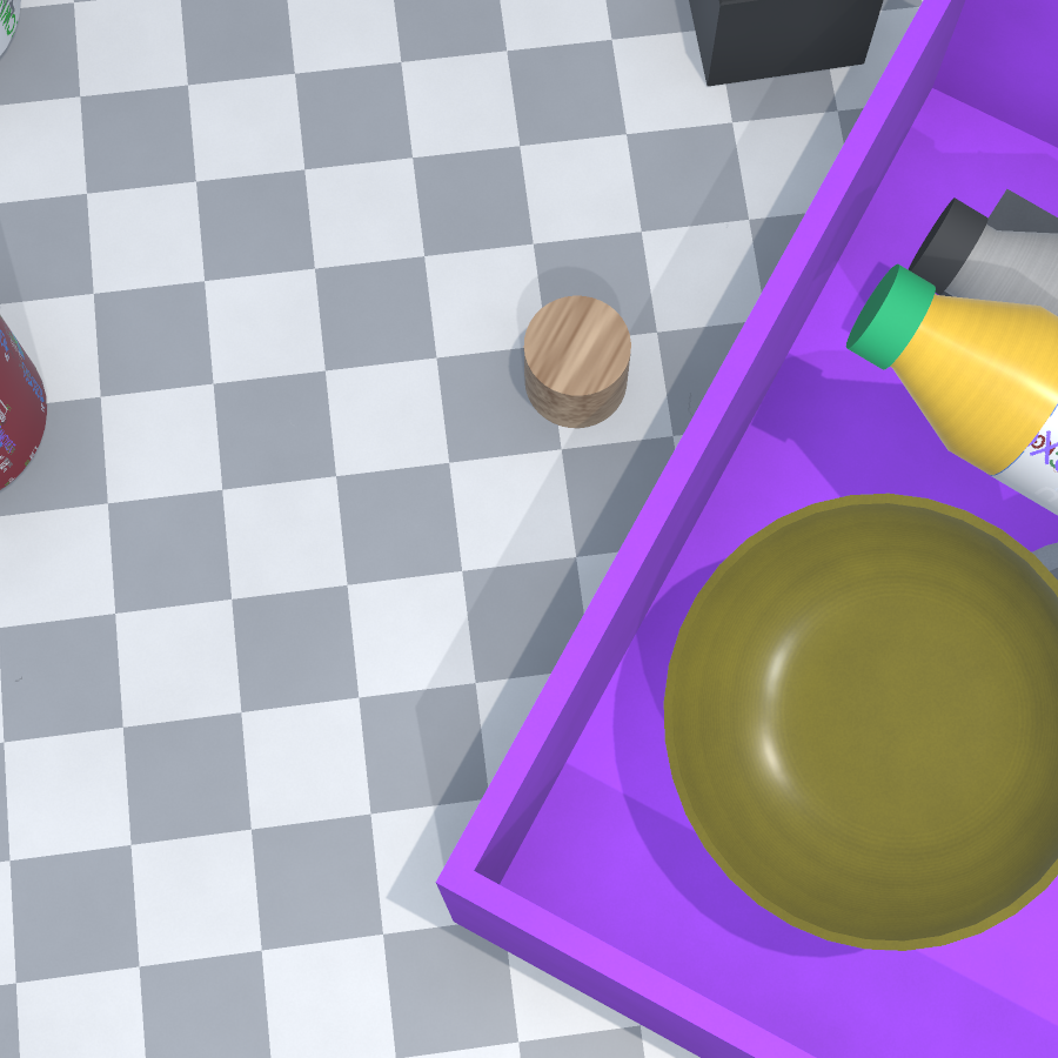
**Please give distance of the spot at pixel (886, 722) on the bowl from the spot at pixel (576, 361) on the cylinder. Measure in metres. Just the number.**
0.179

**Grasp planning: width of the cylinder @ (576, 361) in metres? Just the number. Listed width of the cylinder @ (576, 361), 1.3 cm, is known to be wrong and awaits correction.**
0.038

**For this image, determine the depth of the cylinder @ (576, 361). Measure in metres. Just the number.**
0.709

